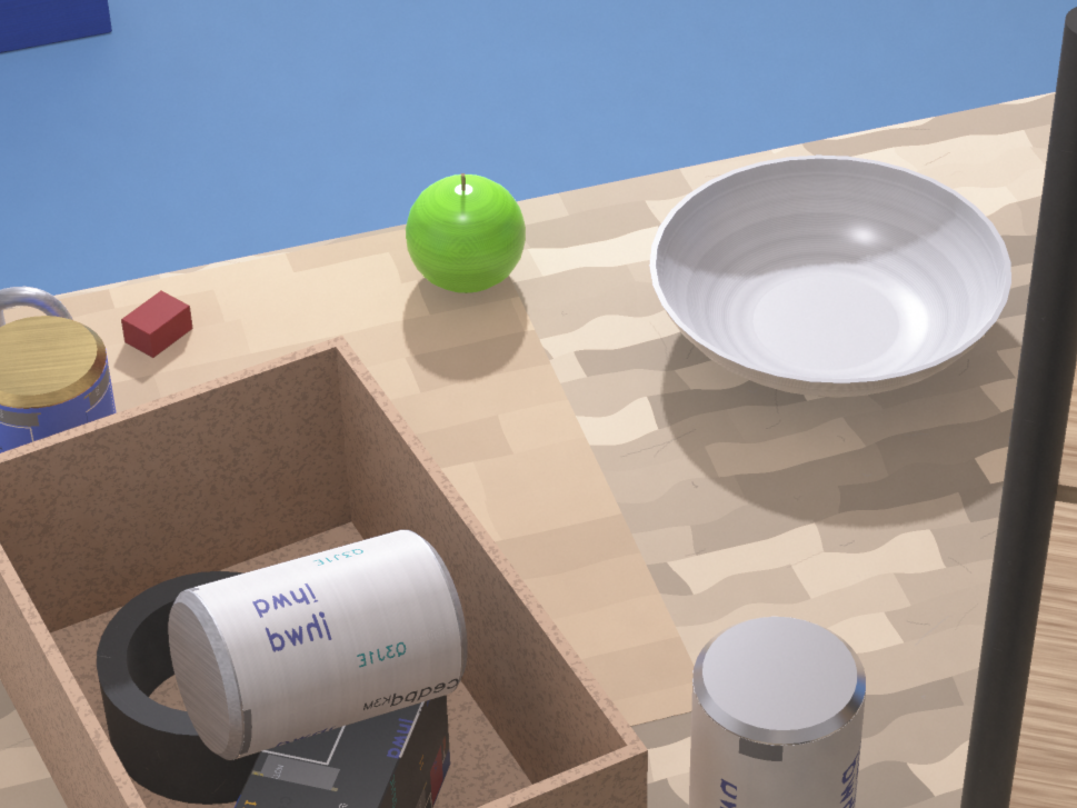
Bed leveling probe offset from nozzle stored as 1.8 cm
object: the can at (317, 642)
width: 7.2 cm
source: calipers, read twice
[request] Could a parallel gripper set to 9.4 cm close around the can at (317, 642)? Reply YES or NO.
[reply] YES
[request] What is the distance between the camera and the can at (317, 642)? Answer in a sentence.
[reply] The can at (317, 642) sits 115.8 cm from the camera.
